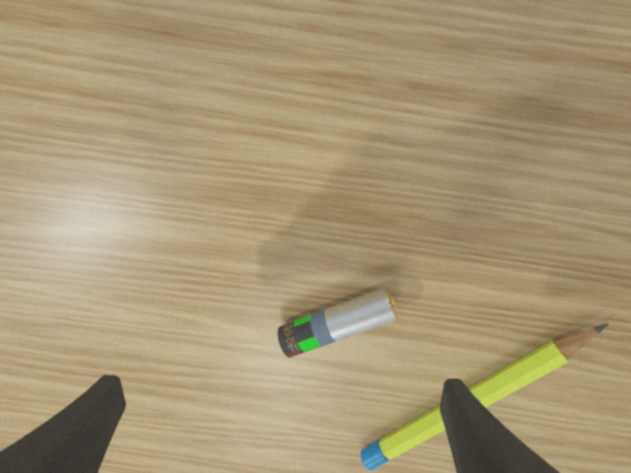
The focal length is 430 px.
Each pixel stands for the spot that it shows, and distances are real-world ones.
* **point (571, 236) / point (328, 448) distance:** 15.5 cm.
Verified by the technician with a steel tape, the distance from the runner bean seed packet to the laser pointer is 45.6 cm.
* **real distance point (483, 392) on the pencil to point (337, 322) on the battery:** 7.7 cm.
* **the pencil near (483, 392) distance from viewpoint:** 19.2 cm.
